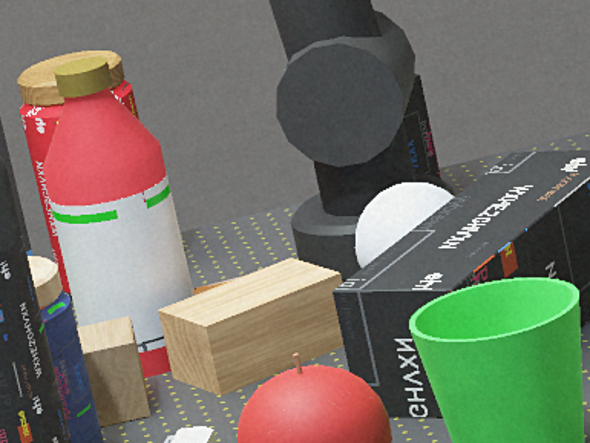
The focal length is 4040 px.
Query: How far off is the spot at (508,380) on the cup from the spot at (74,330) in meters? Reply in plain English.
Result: Around 0.27 m, point to point.
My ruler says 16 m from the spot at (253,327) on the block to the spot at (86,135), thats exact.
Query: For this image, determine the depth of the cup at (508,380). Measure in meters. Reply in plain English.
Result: 1.92 m or so.
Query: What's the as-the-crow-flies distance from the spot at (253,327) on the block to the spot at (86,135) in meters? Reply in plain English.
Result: Roughly 0.14 m. The 16 m figure must have the wrong number or unit.
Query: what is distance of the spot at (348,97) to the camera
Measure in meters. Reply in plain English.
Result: Somewhere near 2.27 m.
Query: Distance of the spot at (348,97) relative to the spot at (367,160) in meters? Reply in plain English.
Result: Straight line: 0.04 m.
